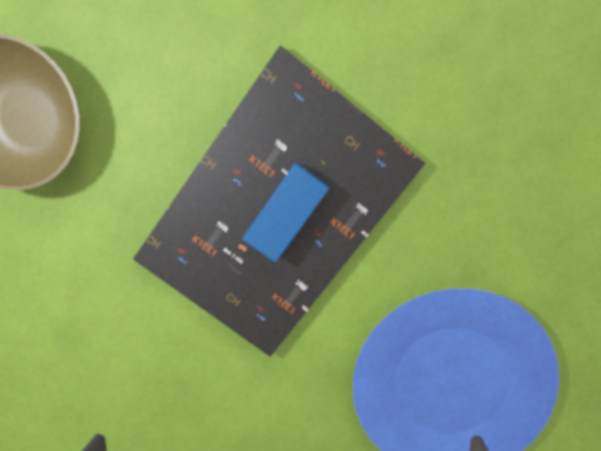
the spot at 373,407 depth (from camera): 45.1 centimetres.
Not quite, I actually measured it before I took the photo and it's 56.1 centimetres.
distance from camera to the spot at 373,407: 56.1 centimetres.
